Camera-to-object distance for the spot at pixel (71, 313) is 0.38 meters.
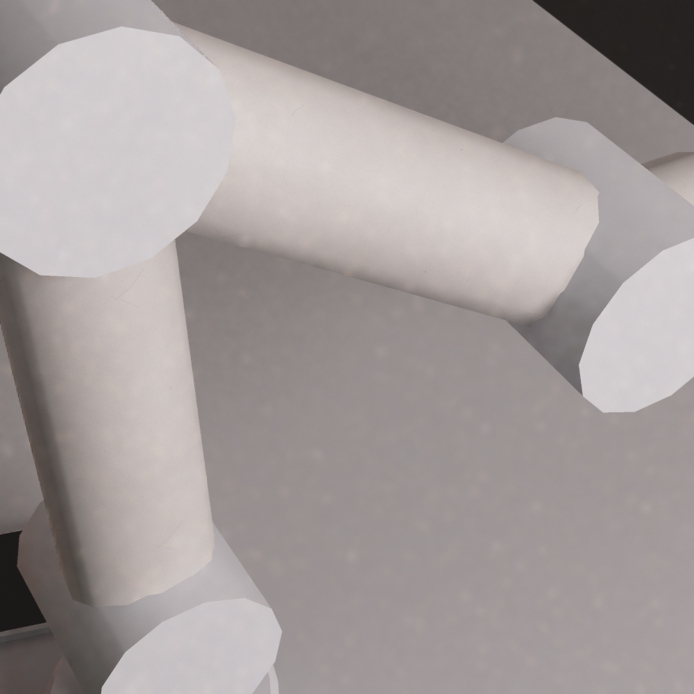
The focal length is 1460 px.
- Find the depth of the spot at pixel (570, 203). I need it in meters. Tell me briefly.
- 0.43 meters from the camera.
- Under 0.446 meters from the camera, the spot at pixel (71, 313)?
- Yes.
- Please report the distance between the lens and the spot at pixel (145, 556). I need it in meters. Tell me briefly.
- The depth is 0.45 meters.
